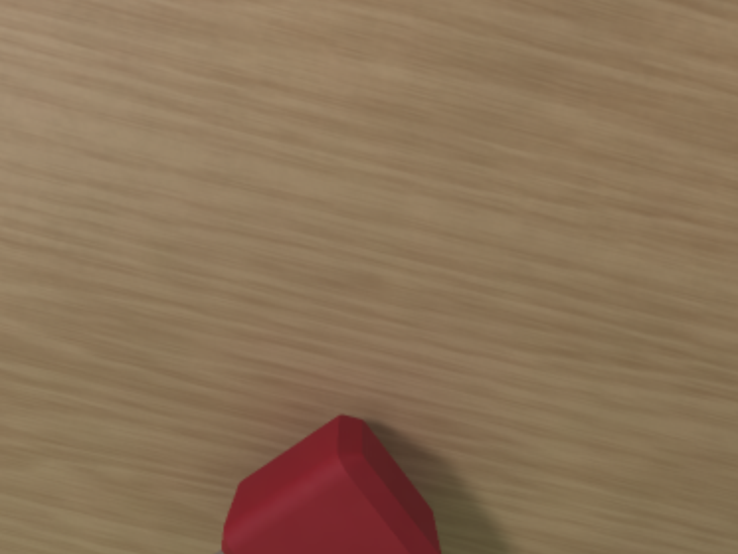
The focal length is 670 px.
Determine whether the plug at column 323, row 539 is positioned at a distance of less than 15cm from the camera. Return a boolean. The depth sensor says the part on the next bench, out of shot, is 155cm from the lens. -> true
